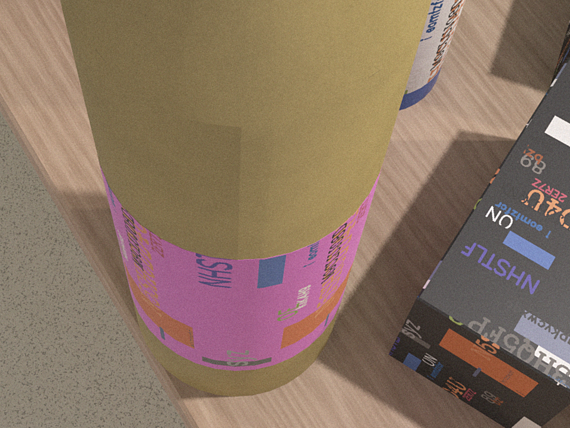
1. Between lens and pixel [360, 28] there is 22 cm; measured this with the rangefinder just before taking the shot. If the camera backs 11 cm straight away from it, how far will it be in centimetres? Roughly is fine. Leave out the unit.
33
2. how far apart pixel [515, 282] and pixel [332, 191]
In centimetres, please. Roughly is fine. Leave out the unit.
14
